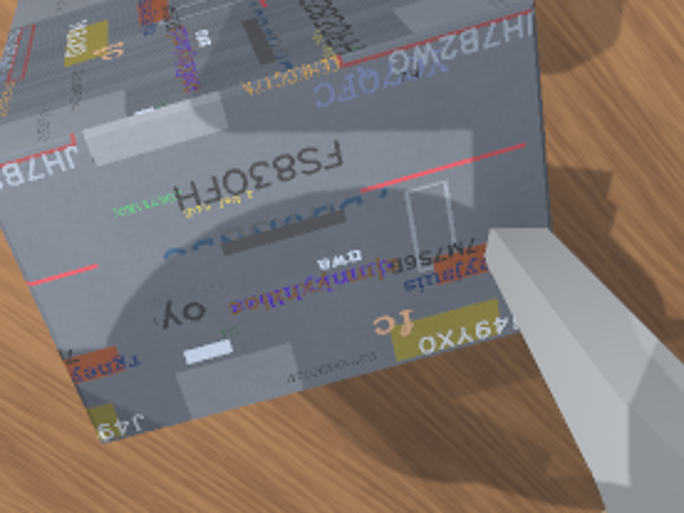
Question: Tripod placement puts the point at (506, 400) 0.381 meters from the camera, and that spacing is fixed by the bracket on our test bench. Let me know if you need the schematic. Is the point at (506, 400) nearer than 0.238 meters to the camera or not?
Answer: No

